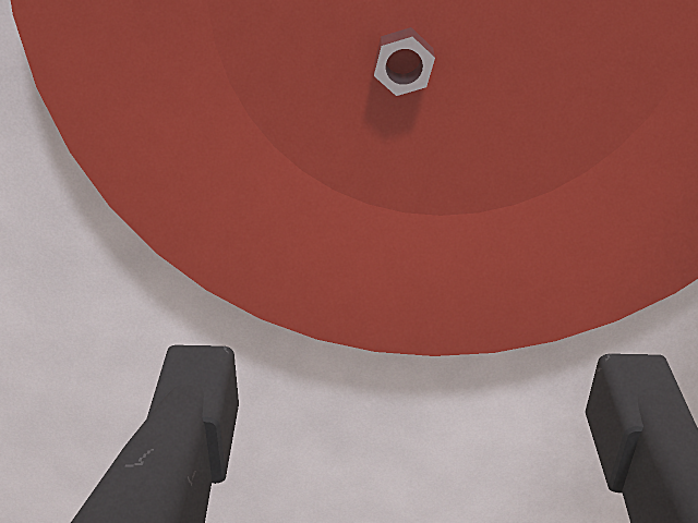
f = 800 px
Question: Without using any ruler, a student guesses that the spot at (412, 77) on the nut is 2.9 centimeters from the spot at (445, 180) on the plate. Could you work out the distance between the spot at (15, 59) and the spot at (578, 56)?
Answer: 17.2 centimeters

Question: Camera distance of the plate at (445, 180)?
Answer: 26.6 centimeters

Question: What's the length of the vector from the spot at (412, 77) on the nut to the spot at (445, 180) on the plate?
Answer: 4 centimeters

